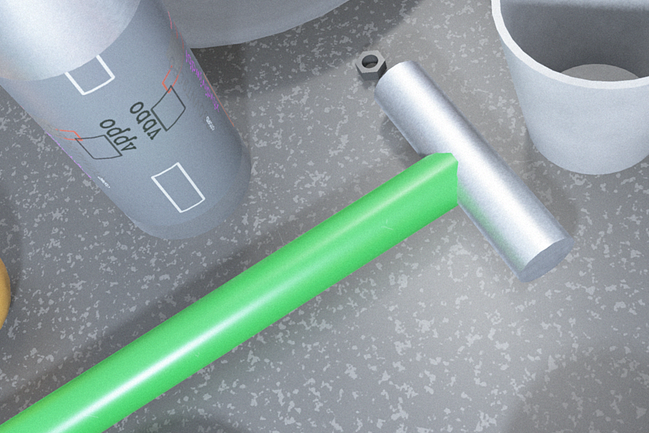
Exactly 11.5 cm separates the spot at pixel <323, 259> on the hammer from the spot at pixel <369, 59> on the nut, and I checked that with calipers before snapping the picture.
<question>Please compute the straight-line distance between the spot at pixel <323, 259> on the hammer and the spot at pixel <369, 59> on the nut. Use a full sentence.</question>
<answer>In the real scene, the spot at pixel <323, 259> on the hammer and the spot at pixel <369, 59> on the nut are separated by 11.5 cm, point to point.</answer>
